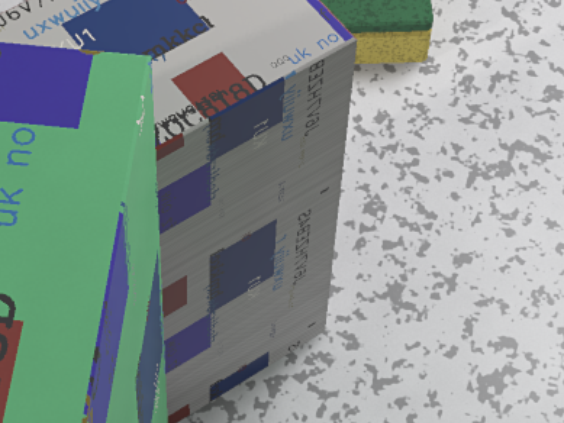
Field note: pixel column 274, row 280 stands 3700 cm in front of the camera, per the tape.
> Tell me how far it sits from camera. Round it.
It looks closer to 55 cm, so I'd double-check that 3700 cm.
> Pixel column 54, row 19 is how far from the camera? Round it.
47 cm
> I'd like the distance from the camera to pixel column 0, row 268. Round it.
36 cm
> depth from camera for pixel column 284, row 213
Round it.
52 cm
